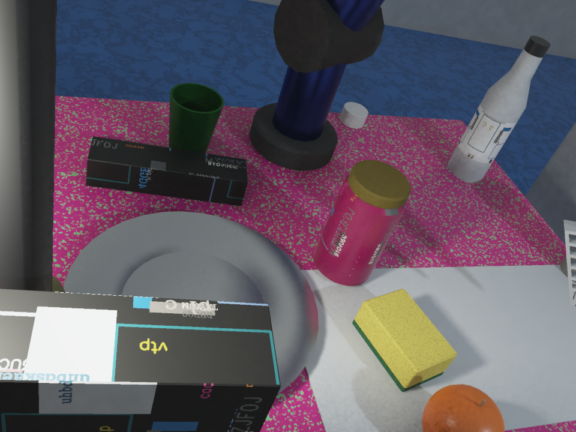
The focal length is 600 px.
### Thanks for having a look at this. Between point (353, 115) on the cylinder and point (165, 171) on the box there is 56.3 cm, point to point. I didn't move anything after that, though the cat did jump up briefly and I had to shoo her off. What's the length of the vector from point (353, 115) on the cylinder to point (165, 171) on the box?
56.3 cm

